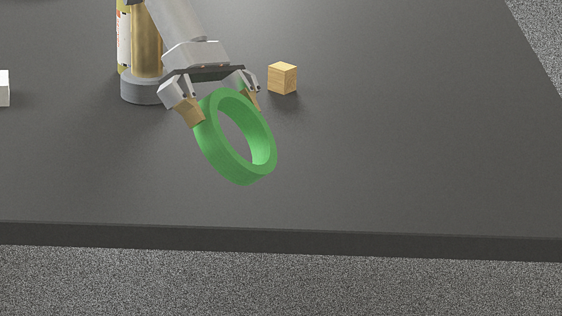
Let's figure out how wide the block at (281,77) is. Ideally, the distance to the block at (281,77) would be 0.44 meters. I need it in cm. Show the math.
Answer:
Depth ≈ 161.2 cm
Opposite edges: (268, 77), (296, 78)
Apparent size = √((296 − 268)² + (78 − 77)²) = 28 px
Focal length ≈ 1190 px
Real size = depth × apparent size / focal length = 161.2 × 28 / 1190 = 3.8 cm
